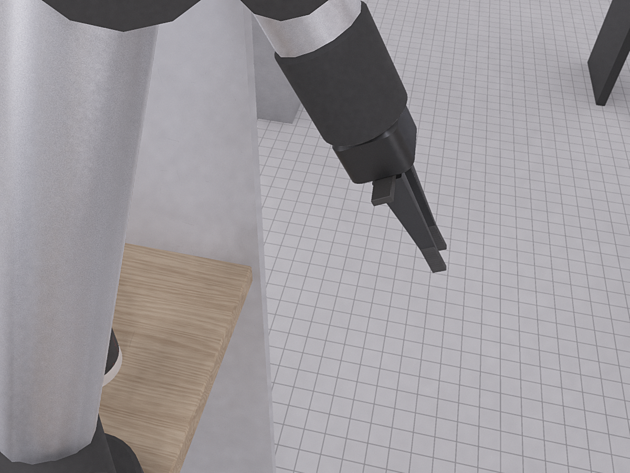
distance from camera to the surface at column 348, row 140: 38.8 cm
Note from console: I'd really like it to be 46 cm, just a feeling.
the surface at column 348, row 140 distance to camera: 38.8 cm
